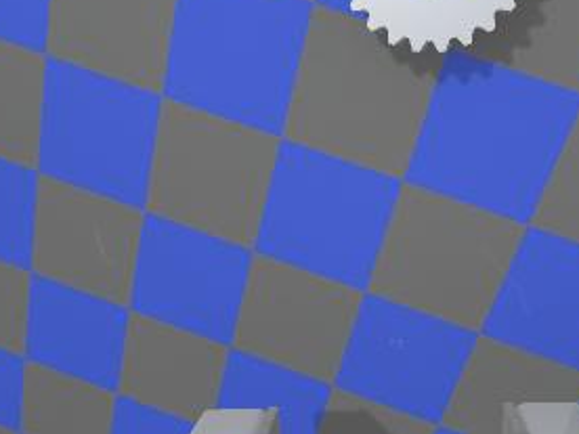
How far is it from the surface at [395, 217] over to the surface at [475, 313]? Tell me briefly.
Roughly 1 inch in a straight line.
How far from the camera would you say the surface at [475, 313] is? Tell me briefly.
4.1 inches, roughly.
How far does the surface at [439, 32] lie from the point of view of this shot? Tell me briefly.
About 3.3 inches from the camera.
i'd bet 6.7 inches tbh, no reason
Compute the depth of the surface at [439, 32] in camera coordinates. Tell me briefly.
About 3.3 inches.
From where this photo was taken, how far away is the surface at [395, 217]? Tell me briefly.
Its depth is about 4.1 inches.
